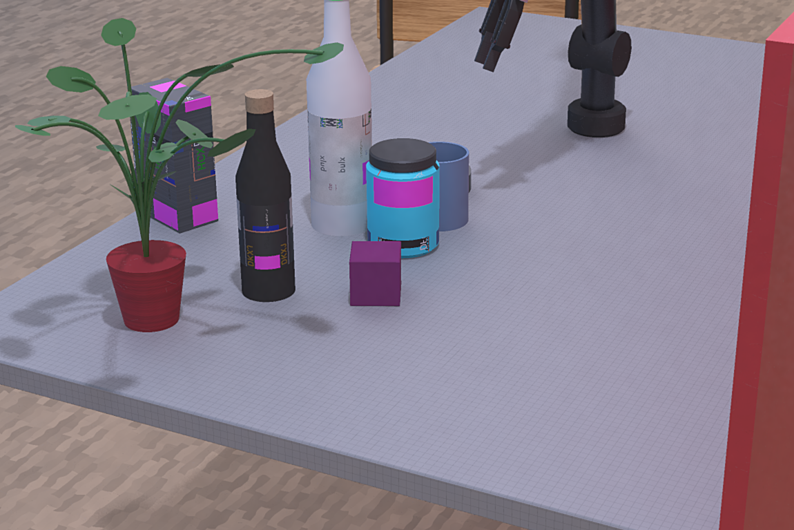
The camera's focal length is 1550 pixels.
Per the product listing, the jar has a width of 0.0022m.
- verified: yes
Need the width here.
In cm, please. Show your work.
0.0022m can't be right, so I'll go by the picture.
Depth ~ 179.5 cm
Endpoints: (366, 198), (438, 198)
Apparent span = 438 - 366 = 72 px
True span = depth * apparent span / focal length = 179.5 * 72 / 1550 = 8.3 cm
